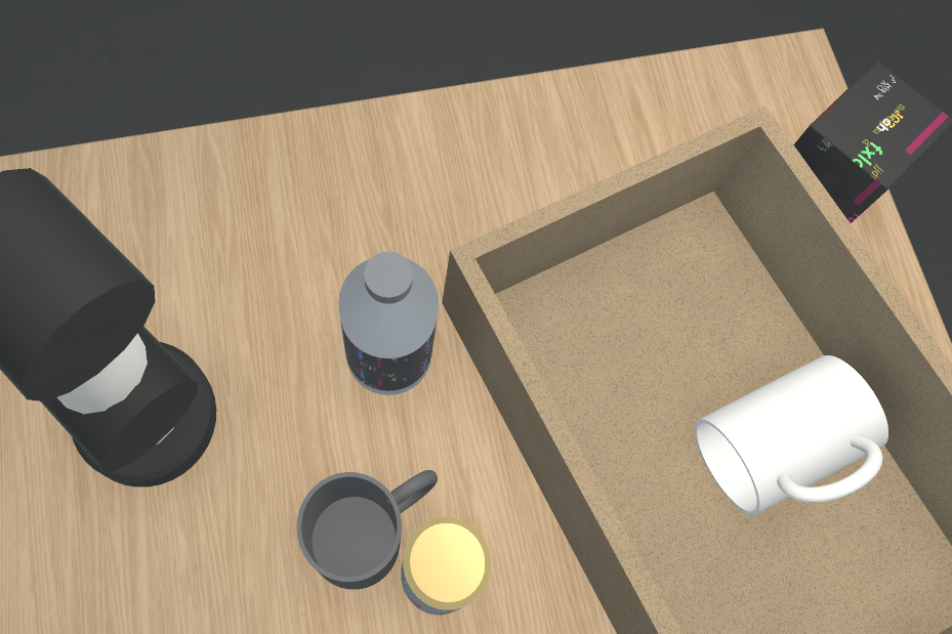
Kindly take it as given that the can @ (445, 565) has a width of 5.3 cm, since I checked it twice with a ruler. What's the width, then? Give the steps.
Actual size ≈ 5.3 cm, as given
No estimate is needed, so the answer is 5.3 cm.
